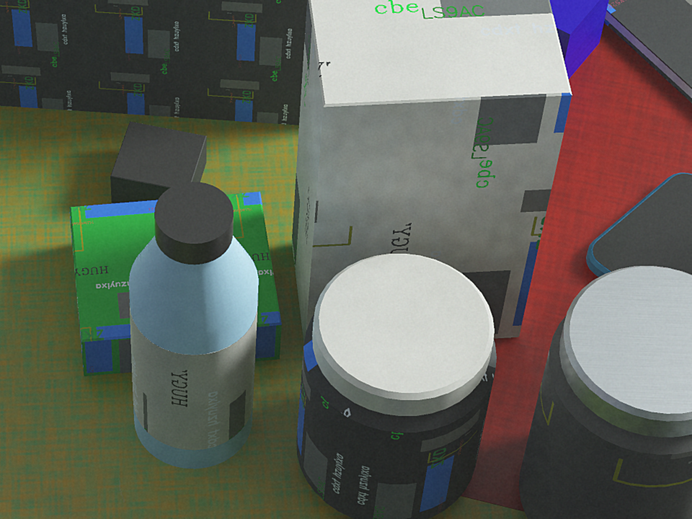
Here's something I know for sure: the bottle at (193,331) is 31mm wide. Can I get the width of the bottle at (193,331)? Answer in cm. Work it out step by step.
Actual size = 3.1 cm (from the question)
Answer: 3.1 cm
